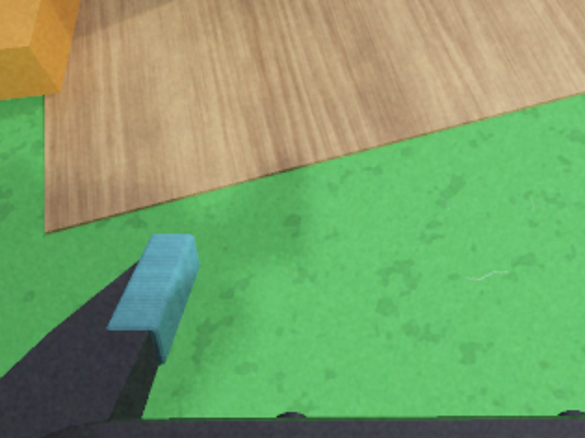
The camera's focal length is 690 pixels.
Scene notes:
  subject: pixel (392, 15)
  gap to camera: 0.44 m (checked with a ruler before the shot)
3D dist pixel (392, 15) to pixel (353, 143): 0.106 m.
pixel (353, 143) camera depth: 0.39 m.
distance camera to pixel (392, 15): 0.44 m.
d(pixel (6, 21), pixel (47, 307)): 0.179 m.
